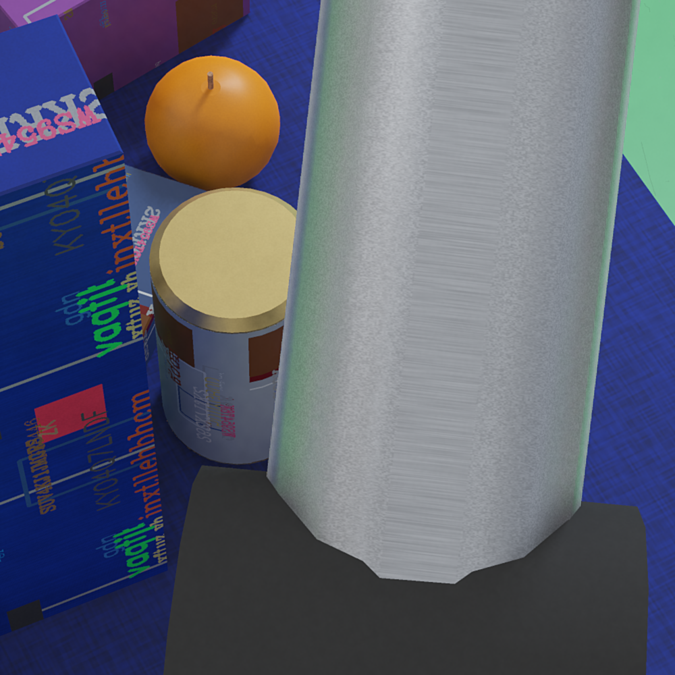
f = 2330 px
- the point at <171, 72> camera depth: 103.7 cm
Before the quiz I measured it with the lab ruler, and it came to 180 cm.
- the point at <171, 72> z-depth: 180 cm
